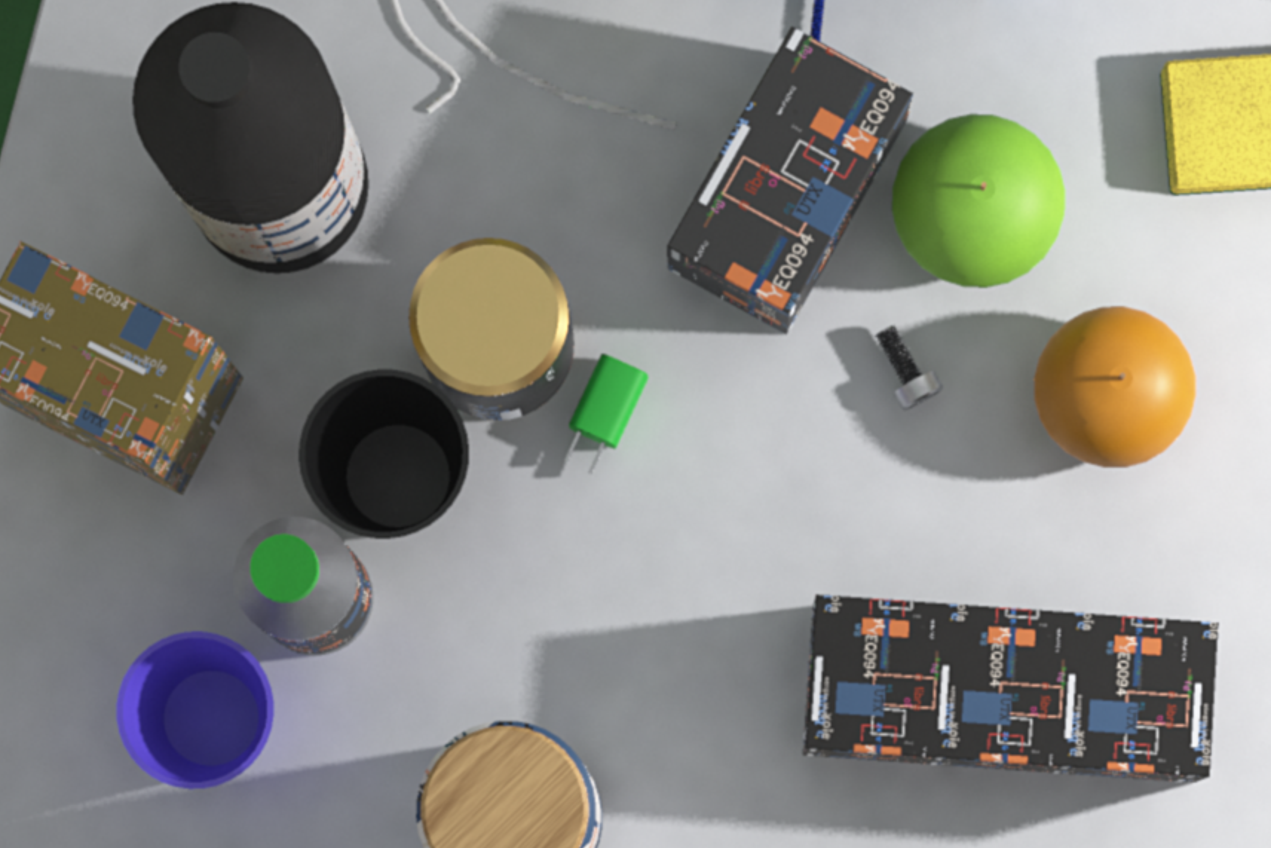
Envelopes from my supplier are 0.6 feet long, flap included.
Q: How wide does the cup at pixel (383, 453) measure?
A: 0.3 feet
